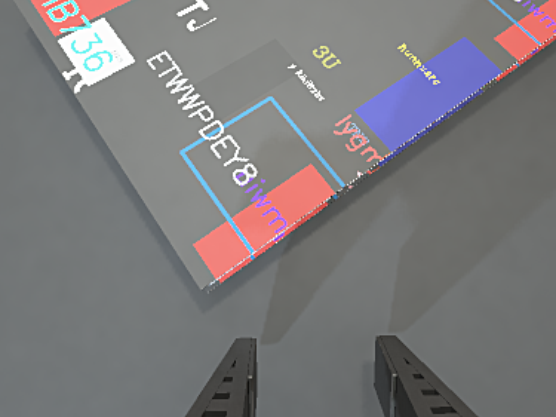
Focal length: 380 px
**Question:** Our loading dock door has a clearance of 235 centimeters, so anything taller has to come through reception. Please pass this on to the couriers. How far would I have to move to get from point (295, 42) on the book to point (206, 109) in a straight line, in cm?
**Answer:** 4.4

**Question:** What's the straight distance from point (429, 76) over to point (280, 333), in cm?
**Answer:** 10.7

